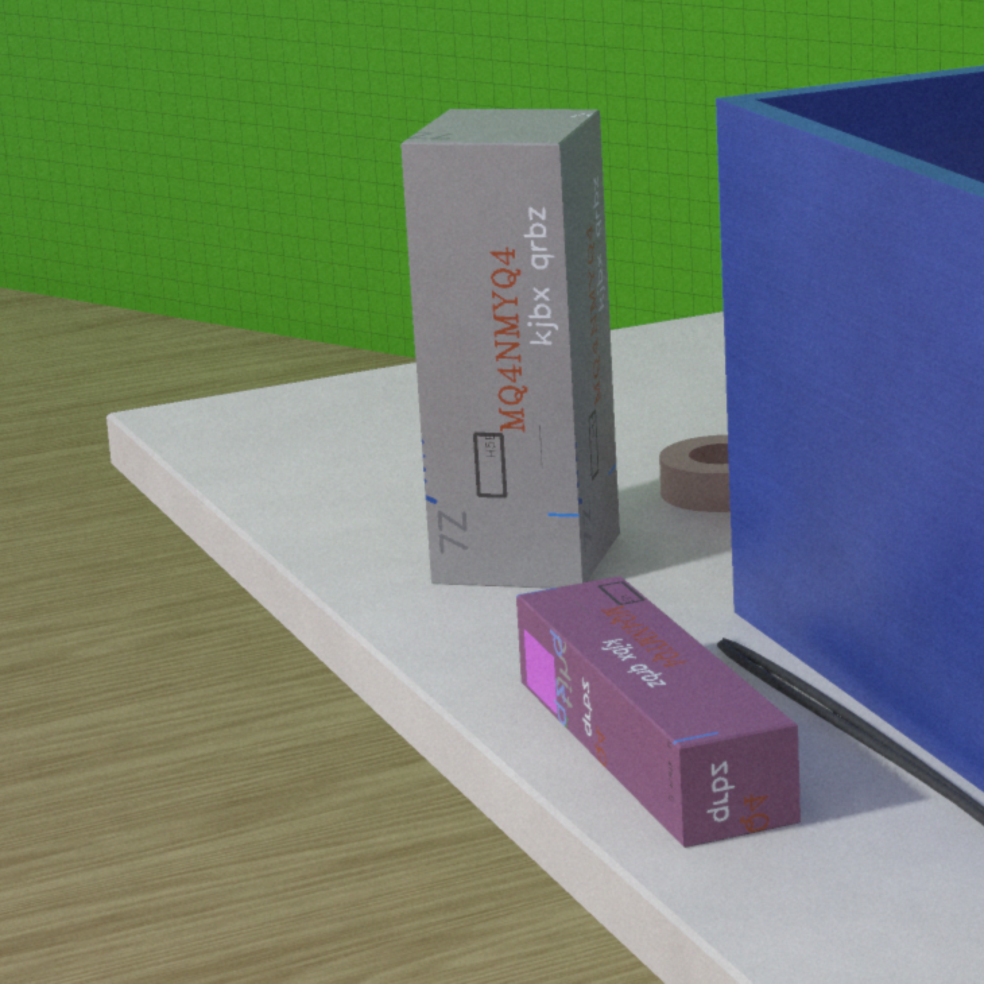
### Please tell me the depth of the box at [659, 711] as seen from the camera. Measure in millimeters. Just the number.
1036

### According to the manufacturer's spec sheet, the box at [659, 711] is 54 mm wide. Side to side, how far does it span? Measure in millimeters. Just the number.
54

